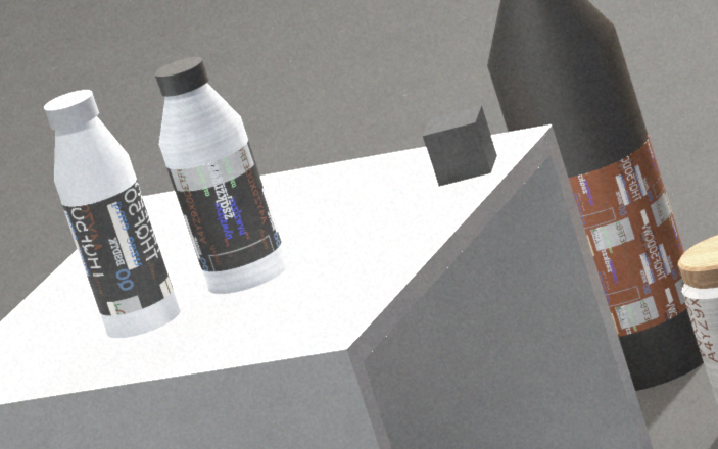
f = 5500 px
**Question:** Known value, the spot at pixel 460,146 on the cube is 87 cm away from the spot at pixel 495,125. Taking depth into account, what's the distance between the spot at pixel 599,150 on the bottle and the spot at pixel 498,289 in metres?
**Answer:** 0.15

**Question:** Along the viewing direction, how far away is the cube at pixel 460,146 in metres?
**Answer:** 3.04

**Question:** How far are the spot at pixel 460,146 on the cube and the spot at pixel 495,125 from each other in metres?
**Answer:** 0.87

